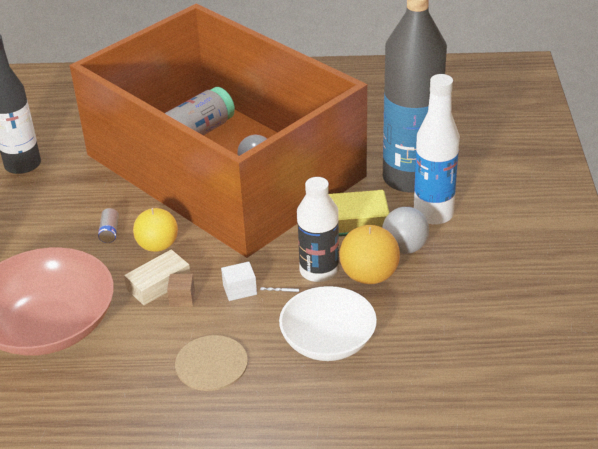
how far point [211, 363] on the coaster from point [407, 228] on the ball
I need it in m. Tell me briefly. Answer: About 0.34m apart.
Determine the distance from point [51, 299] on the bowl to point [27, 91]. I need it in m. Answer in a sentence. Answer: I'd say 0.56m.
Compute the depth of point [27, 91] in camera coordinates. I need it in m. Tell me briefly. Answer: Looks like 1.9m.
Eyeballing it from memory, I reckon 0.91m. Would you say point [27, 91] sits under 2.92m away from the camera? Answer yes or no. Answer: Yes
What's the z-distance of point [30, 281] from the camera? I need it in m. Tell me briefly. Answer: Roughly 1.48m.
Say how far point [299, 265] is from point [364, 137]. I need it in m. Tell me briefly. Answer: approx 0.24m
